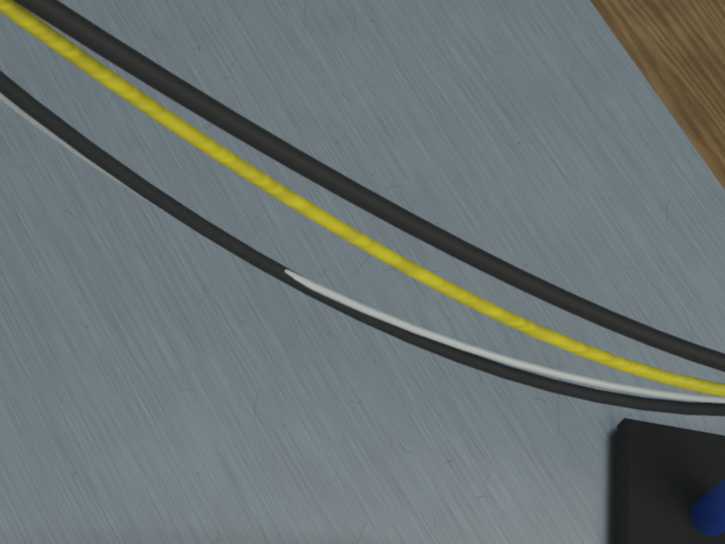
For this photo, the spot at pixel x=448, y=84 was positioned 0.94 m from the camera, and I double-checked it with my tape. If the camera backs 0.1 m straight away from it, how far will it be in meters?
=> 1.04
